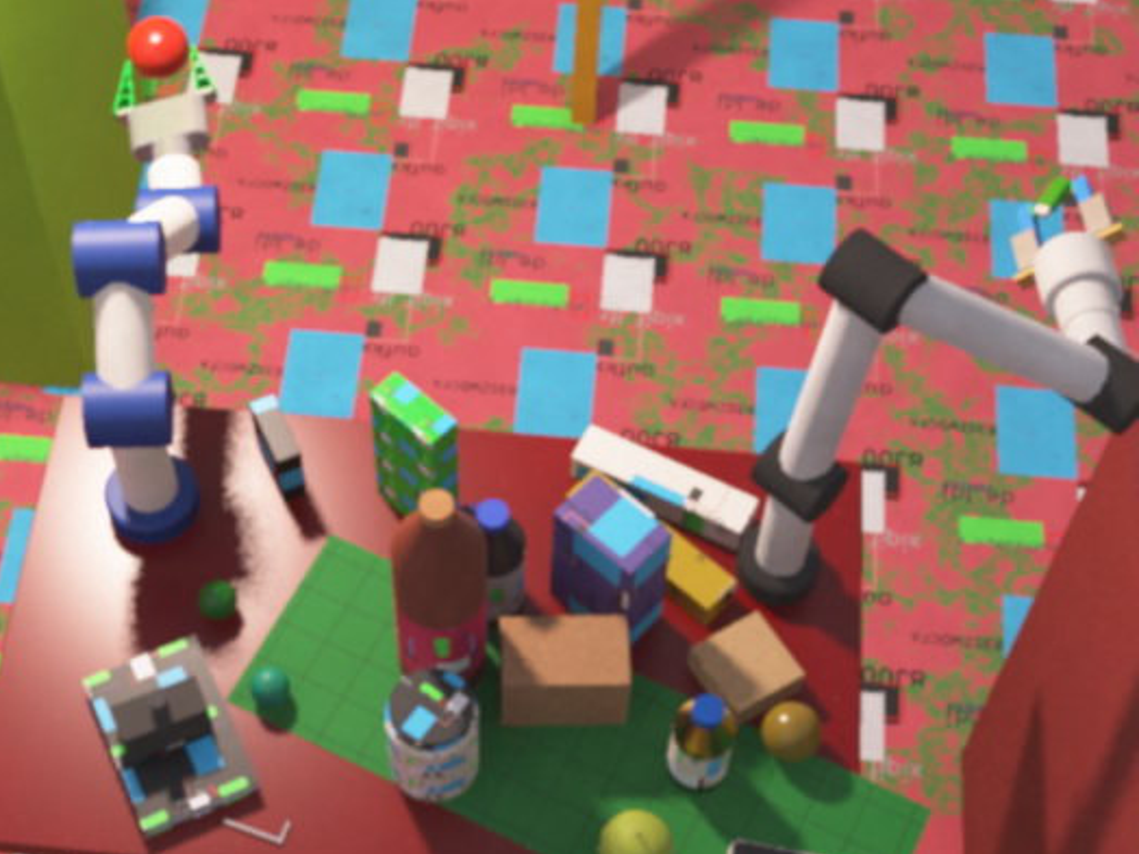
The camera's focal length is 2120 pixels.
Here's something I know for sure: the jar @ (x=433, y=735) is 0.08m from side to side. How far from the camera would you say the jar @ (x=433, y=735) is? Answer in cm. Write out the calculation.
Real size = 8.0 cm (your figure)
Opposite edges: (387, 734), (477, 734)
Size in the image = 477 - 387 = 90 px
Depth = focal length * real size / size in the image = 2120 * 8.0 / 90 = 188.4 cm
